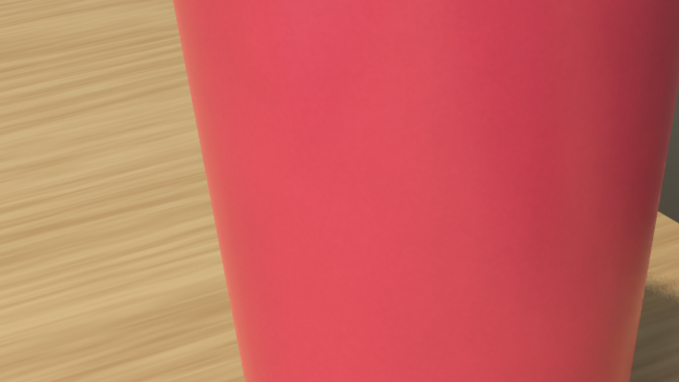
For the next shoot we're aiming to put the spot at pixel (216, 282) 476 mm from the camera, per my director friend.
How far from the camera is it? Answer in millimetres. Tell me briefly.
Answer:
About 387 mm from the camera.
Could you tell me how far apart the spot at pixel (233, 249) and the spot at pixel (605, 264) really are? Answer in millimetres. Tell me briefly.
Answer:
Approximately 51 mm.
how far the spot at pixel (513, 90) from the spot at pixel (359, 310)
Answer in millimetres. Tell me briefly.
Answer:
Estimated: 38 mm.
